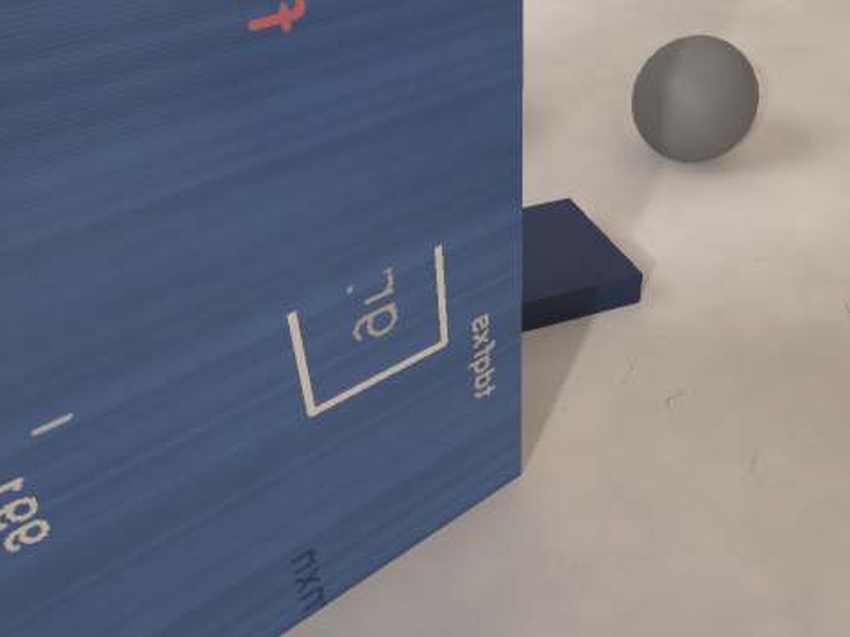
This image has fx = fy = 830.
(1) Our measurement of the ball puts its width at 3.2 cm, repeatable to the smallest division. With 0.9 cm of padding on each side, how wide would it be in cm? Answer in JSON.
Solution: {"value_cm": 5}
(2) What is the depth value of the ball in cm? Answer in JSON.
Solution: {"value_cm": 21.2}
